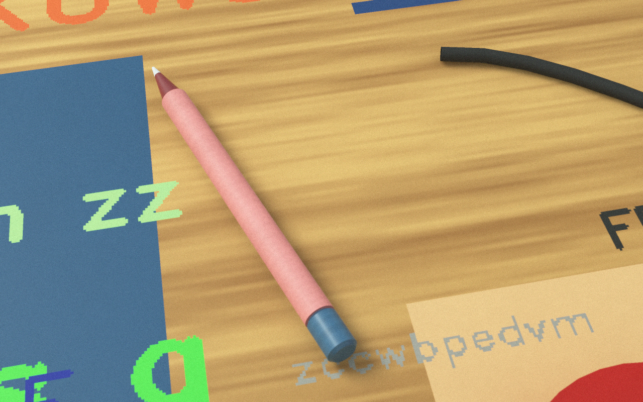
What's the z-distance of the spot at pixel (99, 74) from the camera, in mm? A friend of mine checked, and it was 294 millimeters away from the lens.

294

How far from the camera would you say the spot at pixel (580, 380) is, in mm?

196

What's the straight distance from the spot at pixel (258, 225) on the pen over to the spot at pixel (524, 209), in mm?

79

